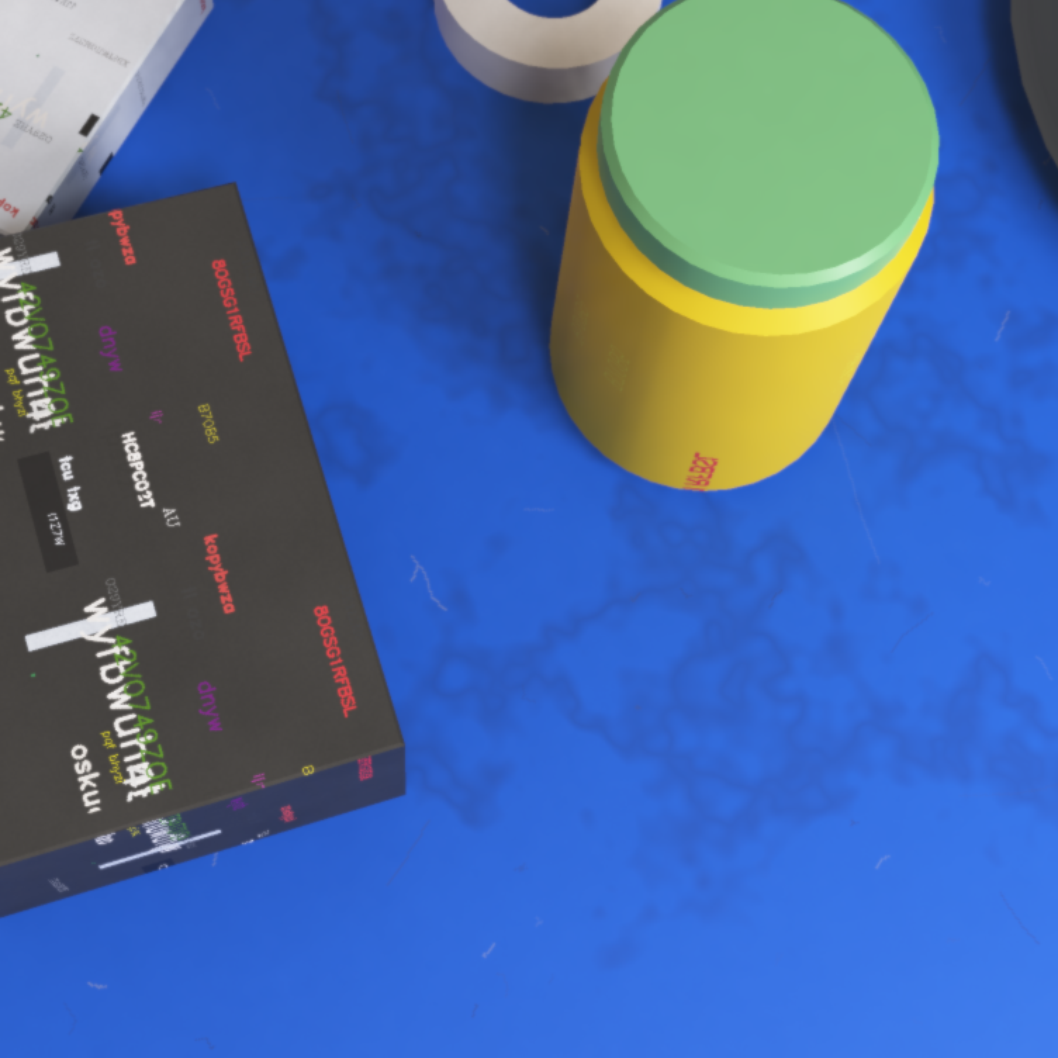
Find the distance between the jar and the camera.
44.2 cm
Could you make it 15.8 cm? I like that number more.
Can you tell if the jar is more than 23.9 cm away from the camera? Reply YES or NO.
YES
